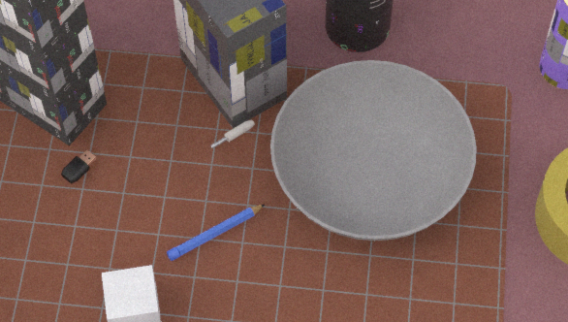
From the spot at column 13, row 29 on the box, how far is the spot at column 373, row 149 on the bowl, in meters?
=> 0.37 m
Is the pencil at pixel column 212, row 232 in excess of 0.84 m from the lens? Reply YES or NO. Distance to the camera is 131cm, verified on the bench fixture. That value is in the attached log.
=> YES
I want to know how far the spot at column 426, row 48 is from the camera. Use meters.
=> 1.42 m
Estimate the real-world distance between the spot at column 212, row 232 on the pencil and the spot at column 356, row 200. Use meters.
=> 0.14 m
